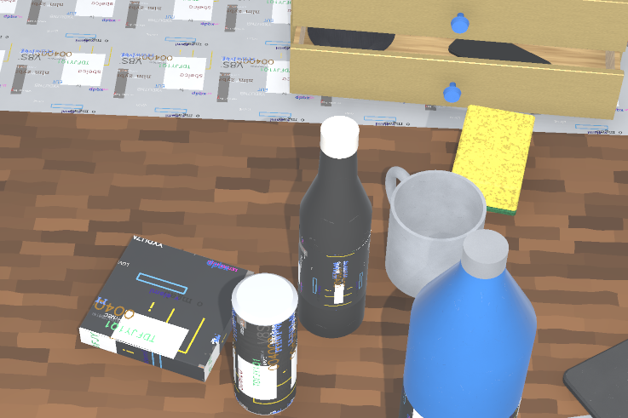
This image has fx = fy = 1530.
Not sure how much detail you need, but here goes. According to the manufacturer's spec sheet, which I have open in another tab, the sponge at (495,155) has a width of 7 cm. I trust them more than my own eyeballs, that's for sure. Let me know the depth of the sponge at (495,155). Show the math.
Real size = 7.0 cm (as stated)
Endpoints: (456, 152), (525, 166)
Size in the image = sqrt((525 - 456)^2 + (166 - 152)^2) = 70 px
Distance from the camera = focal length * real size / size in the image = 1530 * 7.0 / 70 = 153.0 cm
